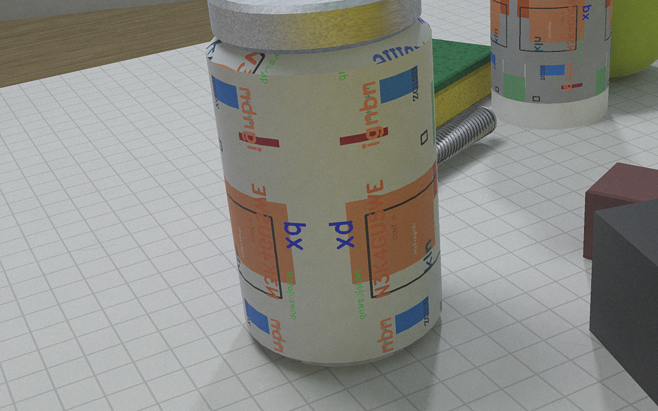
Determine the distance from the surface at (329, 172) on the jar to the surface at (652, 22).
31.7 cm
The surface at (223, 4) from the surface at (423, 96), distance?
7 cm
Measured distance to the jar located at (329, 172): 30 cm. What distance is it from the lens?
30 cm
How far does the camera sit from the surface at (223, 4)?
29.4 cm
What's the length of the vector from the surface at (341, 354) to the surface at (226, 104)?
9.5 cm
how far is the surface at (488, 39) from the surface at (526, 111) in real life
16.9 cm
